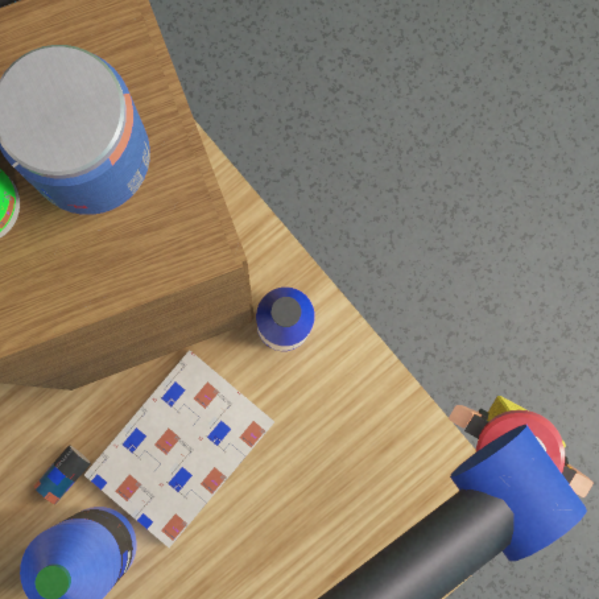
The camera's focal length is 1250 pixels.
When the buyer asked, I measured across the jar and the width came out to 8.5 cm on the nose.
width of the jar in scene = 8.5 cm
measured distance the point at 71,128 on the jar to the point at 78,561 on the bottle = 53.1 cm
